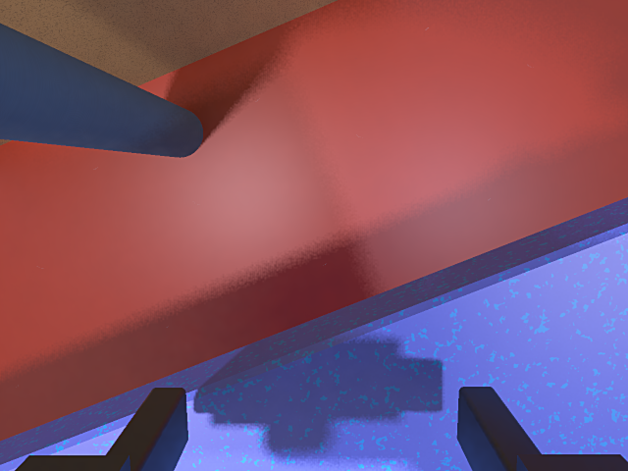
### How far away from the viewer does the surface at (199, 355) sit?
38.2 in.

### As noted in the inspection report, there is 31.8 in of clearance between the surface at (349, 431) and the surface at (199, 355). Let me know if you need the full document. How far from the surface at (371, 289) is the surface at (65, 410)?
23.8 in.

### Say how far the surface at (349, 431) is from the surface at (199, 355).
31.8 in.

